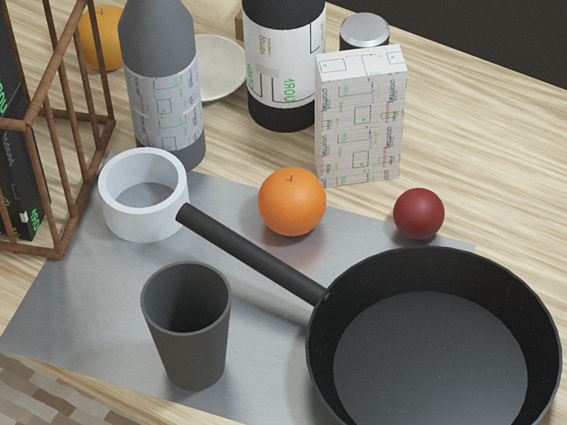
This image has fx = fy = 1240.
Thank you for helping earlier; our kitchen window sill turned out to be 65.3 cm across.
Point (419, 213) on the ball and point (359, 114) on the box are 11.7 cm apart.
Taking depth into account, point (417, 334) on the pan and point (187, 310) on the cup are 22.7 cm apart.
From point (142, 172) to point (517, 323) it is 43 cm.
